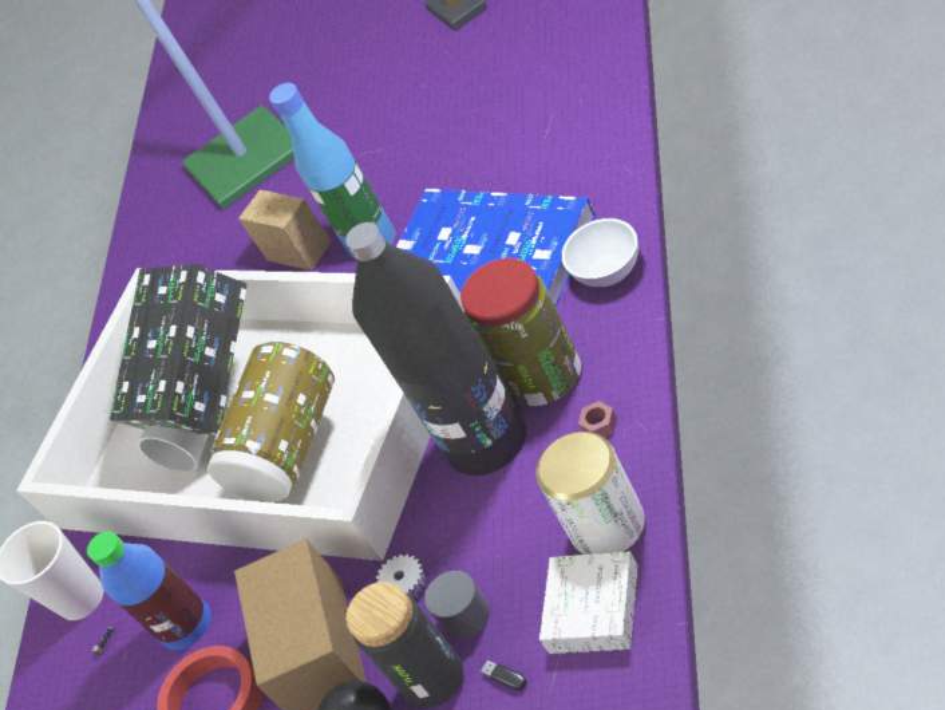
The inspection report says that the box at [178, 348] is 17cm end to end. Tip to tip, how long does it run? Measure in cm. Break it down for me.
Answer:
True size = 17.0 cm (as stated)
So the length is 17.0 cm.
